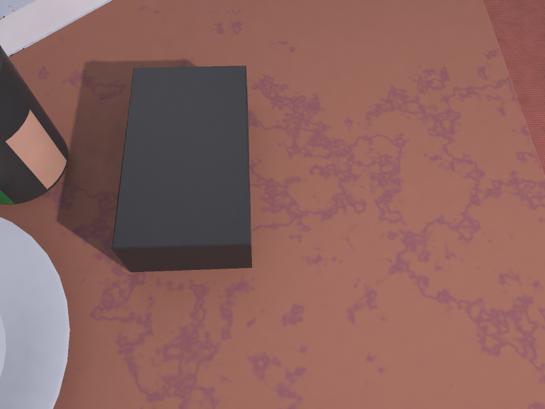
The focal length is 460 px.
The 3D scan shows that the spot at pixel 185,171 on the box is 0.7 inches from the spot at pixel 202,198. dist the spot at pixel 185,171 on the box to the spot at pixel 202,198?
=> 0.7 inches
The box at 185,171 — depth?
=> 9.1 inches
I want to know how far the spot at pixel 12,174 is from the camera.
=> 9.1 inches
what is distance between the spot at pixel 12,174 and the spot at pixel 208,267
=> 4.3 inches
